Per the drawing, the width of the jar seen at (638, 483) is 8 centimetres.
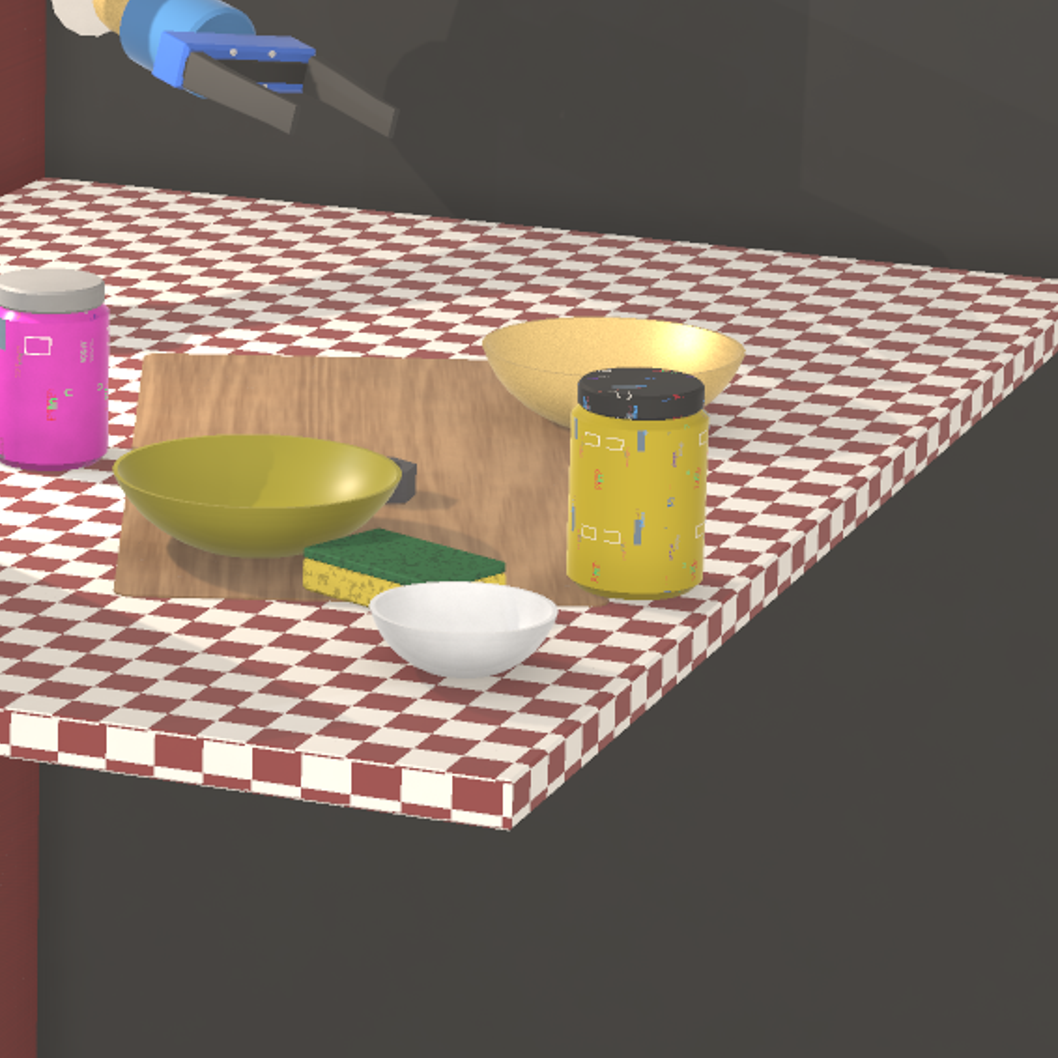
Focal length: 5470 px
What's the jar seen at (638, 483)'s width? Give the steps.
Physical size ~ 8.0 cm (your figure)
There's nothing to calculate: the width is 8.0 cm.
